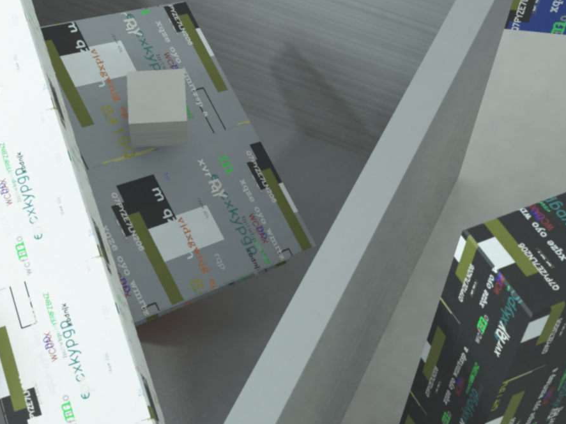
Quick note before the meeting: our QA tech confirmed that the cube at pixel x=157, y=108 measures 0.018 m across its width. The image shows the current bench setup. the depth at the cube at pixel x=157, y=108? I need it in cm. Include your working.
Actual size ≈ 1.8 cm (given)
Endpoints: (128, 109), (186, 106)
Apparent size = sqrt((186 - 128)^2 + (109 - 106)^2) = 58 px
Focal length ≈ 1210 px
Depth = focal length * actual size / apparent size = 1210 * 1.8 / 58 = 37.6 cm
